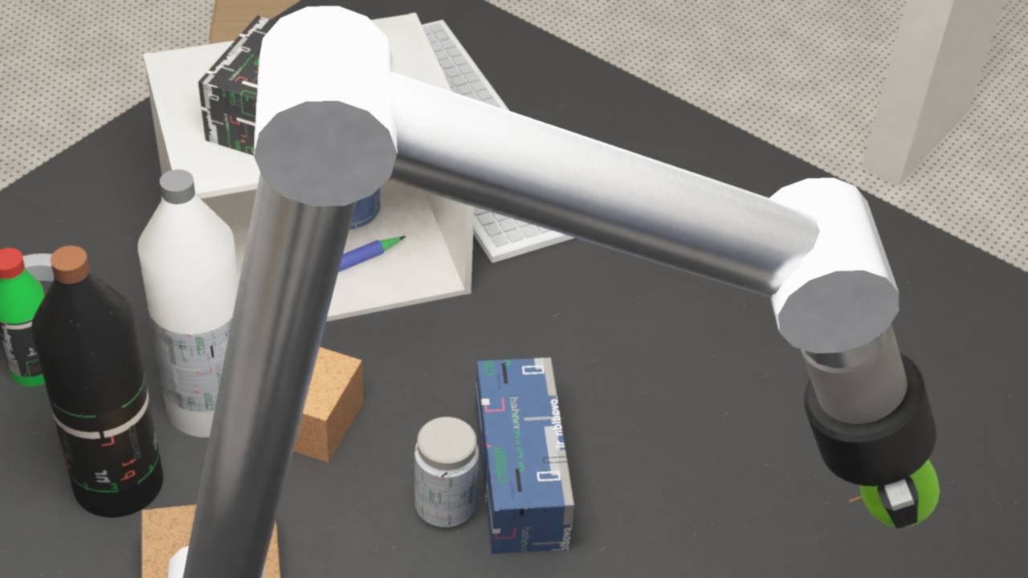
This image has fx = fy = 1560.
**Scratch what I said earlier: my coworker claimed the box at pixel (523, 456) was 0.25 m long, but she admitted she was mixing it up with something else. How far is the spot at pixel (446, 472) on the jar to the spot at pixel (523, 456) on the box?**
Roughly 0.08 m in a straight line.

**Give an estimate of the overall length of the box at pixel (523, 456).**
It comes to about 0.2 m.

